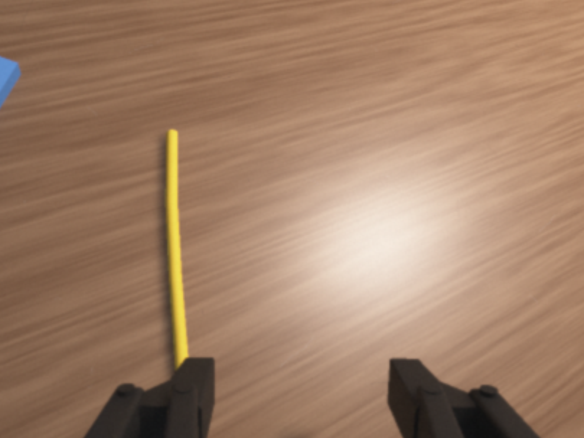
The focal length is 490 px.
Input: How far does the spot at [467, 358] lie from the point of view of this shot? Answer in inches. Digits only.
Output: 8.2
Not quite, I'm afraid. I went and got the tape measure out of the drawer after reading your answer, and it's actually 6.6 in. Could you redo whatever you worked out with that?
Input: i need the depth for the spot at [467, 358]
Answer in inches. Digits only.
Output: 6.6
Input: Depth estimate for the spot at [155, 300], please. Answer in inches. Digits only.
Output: 5.6
